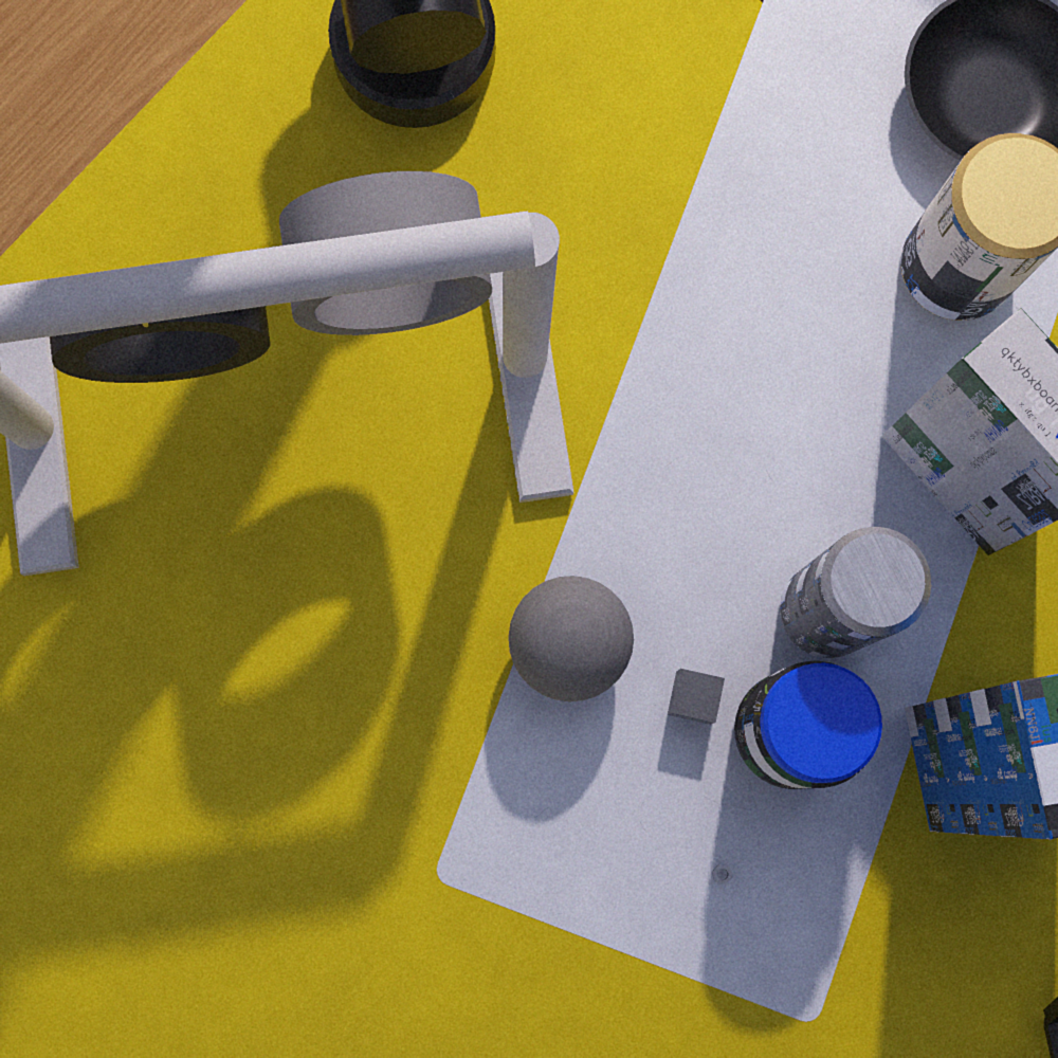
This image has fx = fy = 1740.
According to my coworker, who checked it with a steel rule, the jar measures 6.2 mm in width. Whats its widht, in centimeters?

It looks closer to 6.2 centimetres, so I'd double-check that 6.2 mm.

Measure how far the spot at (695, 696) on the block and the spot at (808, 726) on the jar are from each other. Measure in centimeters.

8.9 centimetres

